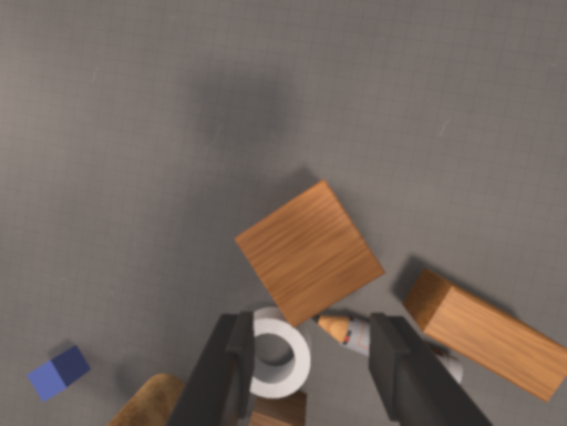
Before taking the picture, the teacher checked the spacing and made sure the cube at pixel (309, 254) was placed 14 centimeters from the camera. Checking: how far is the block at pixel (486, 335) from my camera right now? The camera is 14.2 centimeters from the block at pixel (486, 335).
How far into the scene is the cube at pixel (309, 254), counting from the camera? 14 centimeters from the camera.
